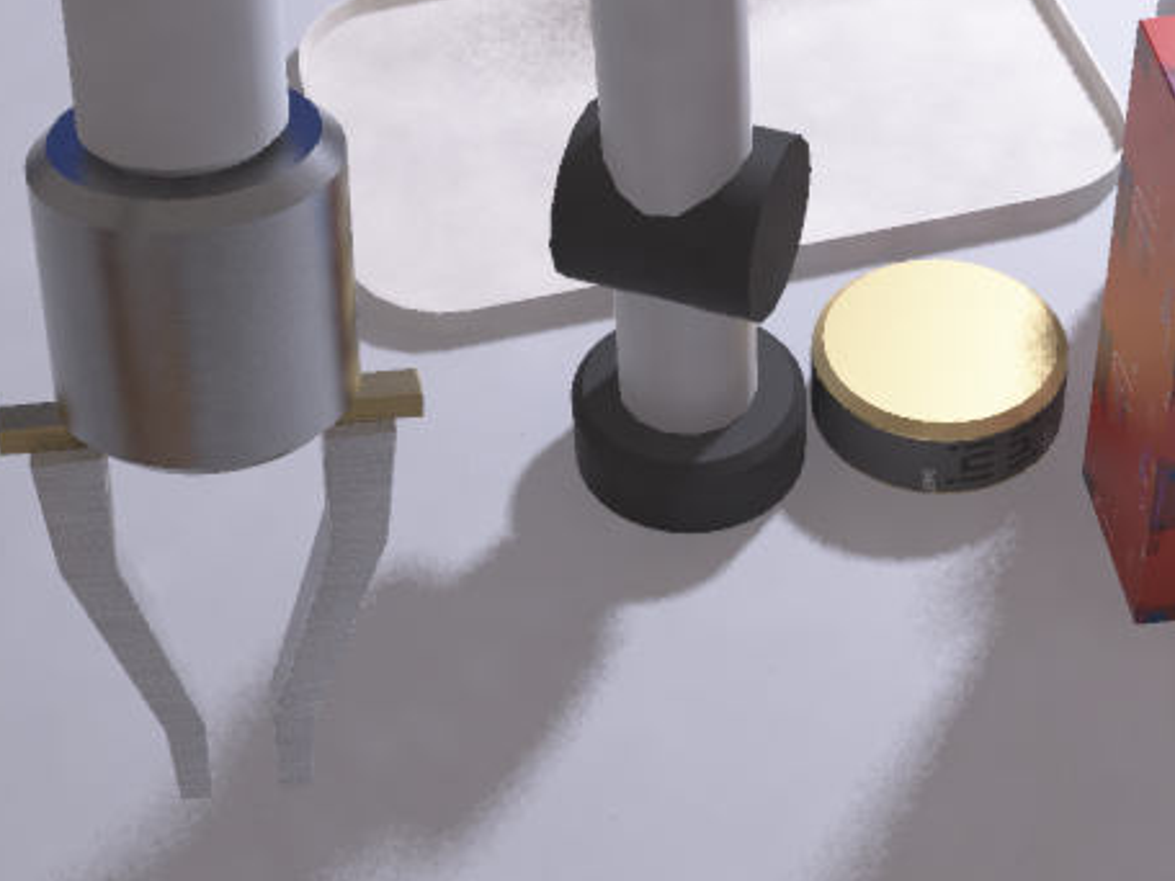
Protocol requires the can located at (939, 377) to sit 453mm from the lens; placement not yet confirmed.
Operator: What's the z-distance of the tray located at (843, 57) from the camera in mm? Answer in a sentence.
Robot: Relative to the camera, the tray located at (843, 57) sits at a depth of 1017mm.
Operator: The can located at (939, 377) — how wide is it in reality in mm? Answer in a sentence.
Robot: The can located at (939, 377) has a width of 82mm.
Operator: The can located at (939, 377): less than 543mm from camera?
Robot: No
